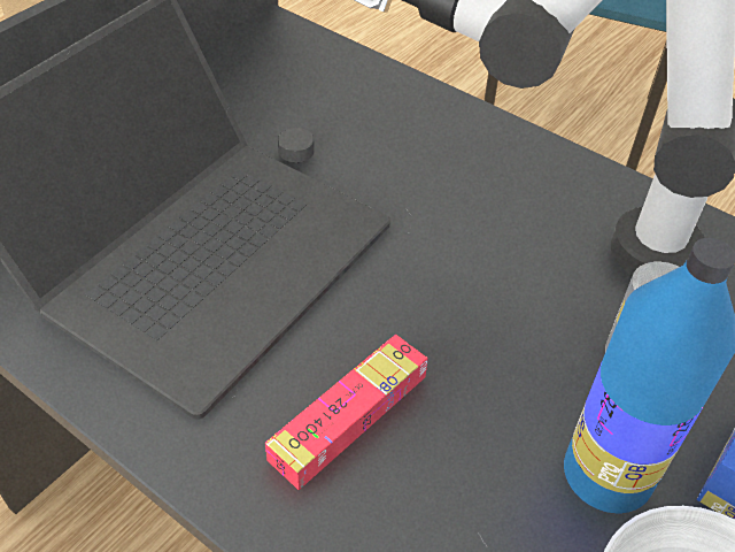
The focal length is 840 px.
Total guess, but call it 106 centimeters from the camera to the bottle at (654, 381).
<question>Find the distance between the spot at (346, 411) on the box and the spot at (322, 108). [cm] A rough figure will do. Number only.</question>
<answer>53</answer>
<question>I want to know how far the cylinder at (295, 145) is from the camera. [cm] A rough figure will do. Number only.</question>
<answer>111</answer>
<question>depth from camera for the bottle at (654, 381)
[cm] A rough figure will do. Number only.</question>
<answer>65</answer>
